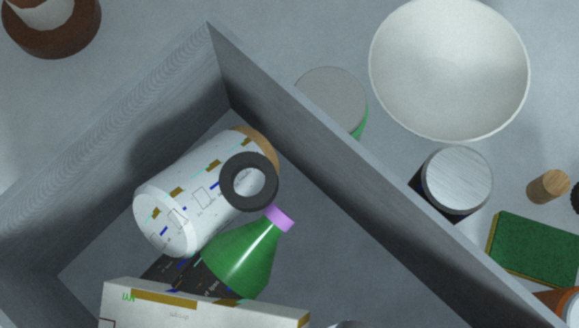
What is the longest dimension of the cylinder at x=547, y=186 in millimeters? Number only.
53
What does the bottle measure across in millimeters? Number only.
67
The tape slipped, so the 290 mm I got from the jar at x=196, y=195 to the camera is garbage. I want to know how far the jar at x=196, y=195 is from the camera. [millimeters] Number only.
537
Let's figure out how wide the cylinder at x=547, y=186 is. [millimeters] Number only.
31
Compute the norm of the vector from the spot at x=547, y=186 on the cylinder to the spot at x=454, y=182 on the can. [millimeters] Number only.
135
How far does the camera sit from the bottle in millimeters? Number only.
529
